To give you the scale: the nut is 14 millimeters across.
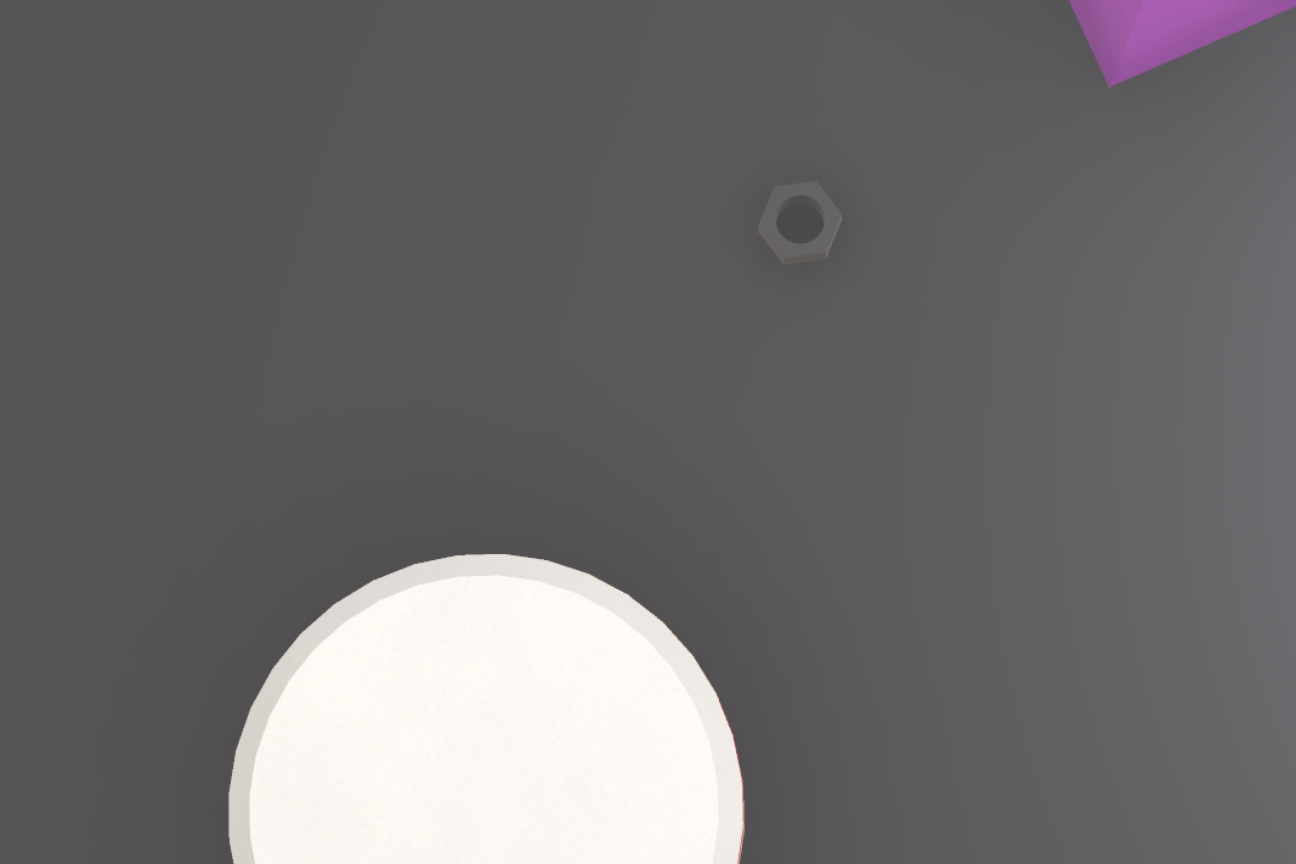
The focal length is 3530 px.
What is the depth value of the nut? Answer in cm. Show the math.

True span: about 1.4 cm, as given
Endpoints: (759, 228), (841, 217)
Apparent span = sqrt((841 - 759)^2 + (228 - 217)^2) = 83 px
Distance from the camera = focal length * true span / apparent span = 3530 * 1.4 / 83 = 59.5 cm
